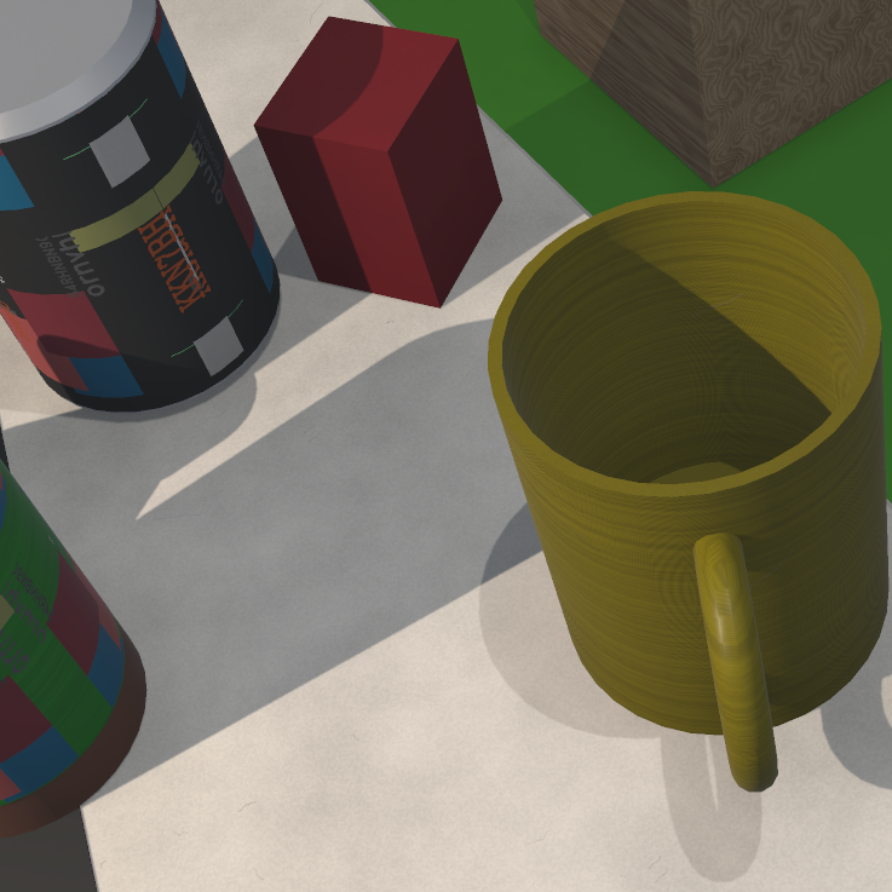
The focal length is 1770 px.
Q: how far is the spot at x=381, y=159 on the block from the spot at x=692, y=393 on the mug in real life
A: 10.5 centimeters
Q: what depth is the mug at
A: 43.6 centimeters
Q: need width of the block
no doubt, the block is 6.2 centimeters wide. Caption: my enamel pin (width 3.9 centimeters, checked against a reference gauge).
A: 6.2 centimeters
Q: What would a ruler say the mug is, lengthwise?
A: 13 centimeters
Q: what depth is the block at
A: 47.9 centimeters
